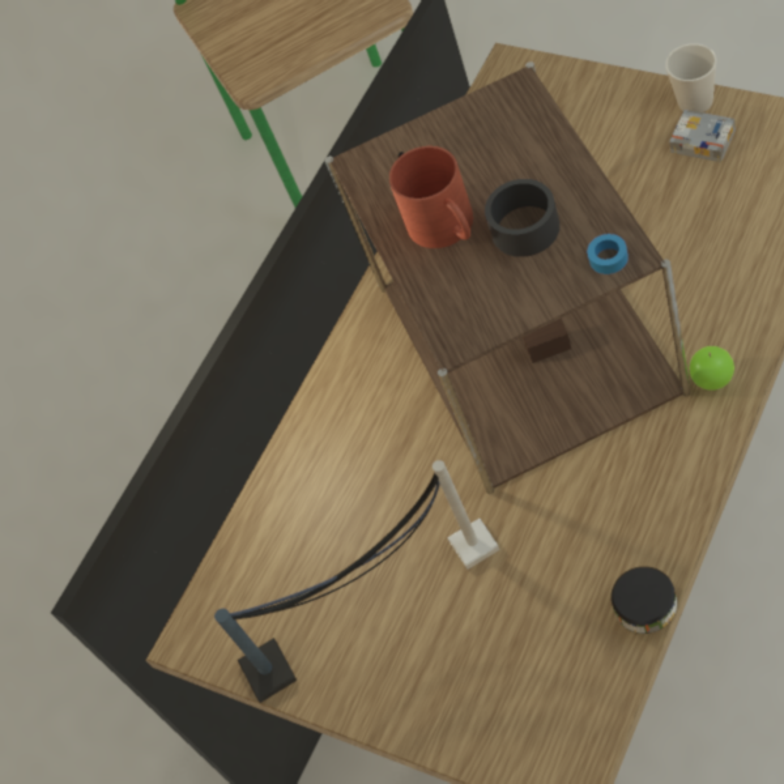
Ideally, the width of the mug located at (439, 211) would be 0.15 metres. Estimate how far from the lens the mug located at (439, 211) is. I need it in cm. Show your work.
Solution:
Physical span ≈ 8.6 cm
Opposite edges: (399, 208), (462, 186)
Span in pixels = √((462 - 399)² + (208 - 186)²) = 67 px
Focal length ≈ 1520 px
Depth = focal length · physical span / span in pixels = 1520 · 8.6 / 67 = 195.1 cm
